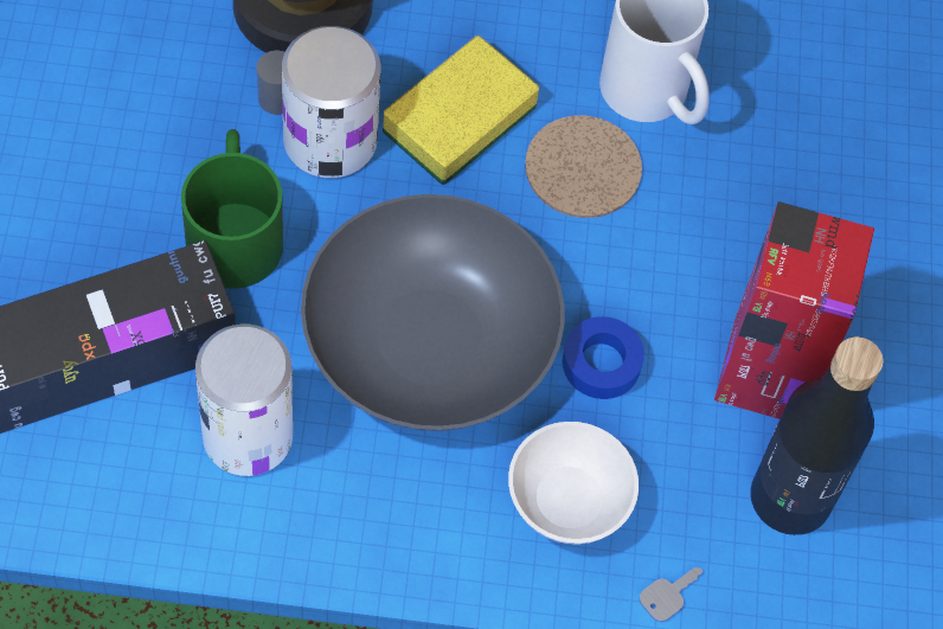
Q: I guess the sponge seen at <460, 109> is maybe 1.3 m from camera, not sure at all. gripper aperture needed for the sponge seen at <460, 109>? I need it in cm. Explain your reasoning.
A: Depth ≈ 174.2 cm
Edge pixels: (430, 73), (491, 145)
Span in the image = √((491 − 430)² + (145 − 73)²) = 94 px
Focal length ≈ 2230 px
Real span = depth × span in the image / focal length = 174.2 × 94 / 2230 = 7.3 cm
